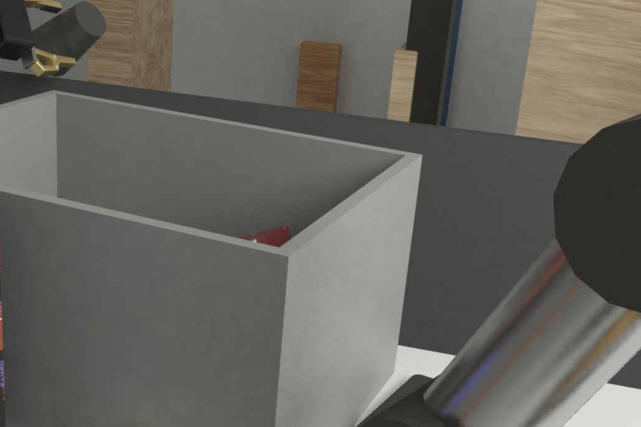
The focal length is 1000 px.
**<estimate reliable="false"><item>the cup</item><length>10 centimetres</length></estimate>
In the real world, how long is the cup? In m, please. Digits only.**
0.09

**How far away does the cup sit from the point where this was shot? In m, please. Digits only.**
1.31

